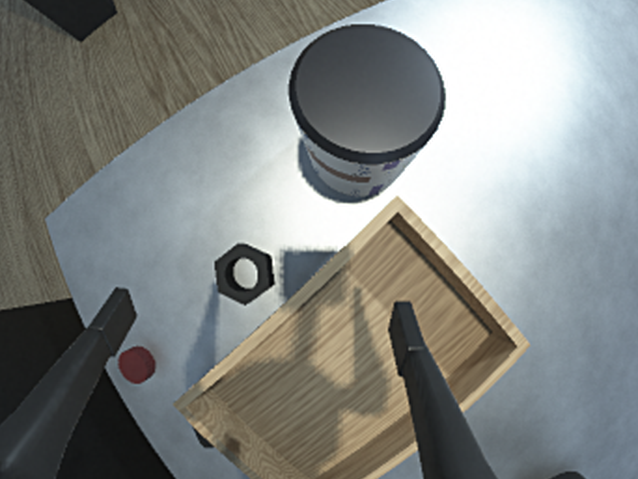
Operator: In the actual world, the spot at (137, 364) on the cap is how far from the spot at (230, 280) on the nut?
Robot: 11.5cm.
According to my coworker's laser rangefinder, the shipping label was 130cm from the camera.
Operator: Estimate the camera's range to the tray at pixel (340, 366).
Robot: 24.5cm.
